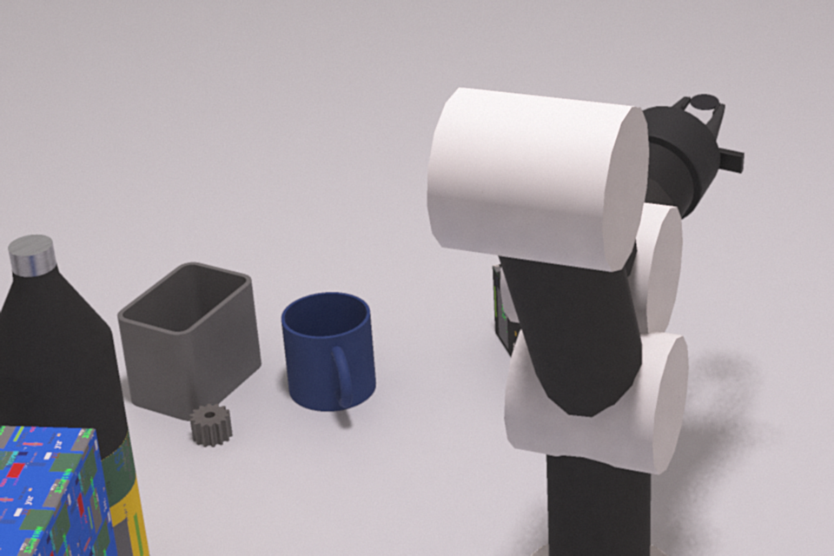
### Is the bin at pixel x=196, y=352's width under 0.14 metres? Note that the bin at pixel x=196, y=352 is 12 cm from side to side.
yes

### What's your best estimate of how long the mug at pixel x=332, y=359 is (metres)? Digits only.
0.11

